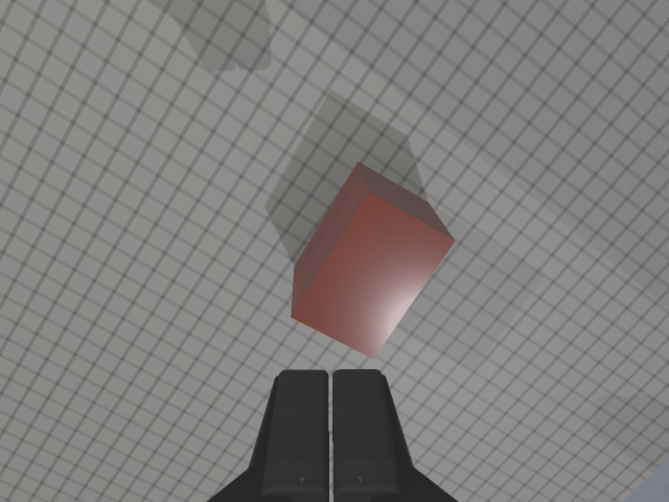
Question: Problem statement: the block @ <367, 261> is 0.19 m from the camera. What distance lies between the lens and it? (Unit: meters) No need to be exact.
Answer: 0.19 m.

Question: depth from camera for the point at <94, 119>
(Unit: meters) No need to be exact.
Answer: Around 0.22 m.

